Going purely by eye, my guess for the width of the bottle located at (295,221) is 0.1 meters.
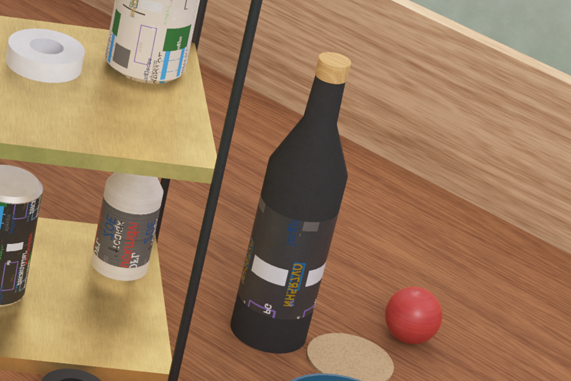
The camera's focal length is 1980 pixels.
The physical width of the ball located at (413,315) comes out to 0.06 meters.
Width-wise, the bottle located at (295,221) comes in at 0.07 meters.
